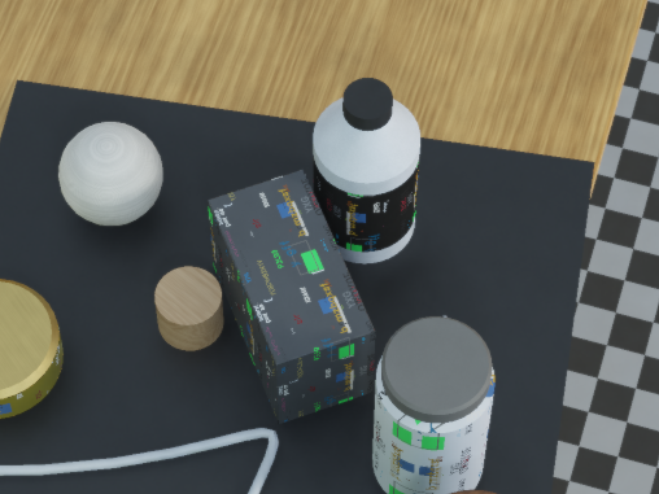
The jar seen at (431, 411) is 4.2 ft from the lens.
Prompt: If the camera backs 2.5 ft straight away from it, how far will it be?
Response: 6.7 ft

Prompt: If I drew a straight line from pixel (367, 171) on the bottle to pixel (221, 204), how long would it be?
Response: 0.3 ft

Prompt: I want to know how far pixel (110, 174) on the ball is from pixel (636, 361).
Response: 3.6 ft

